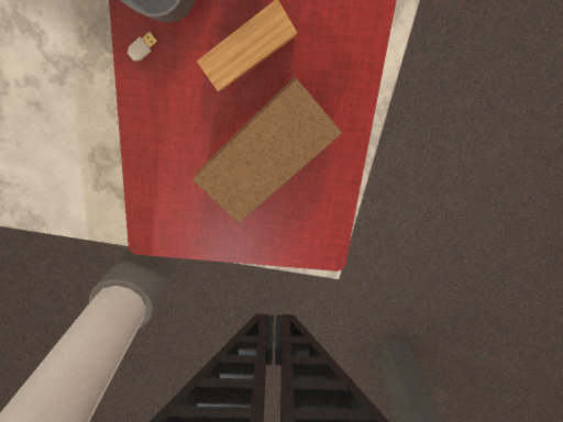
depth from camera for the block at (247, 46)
13.7 inches
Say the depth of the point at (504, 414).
70.2 inches
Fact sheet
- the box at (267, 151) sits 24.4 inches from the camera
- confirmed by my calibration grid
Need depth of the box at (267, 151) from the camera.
24.4 inches
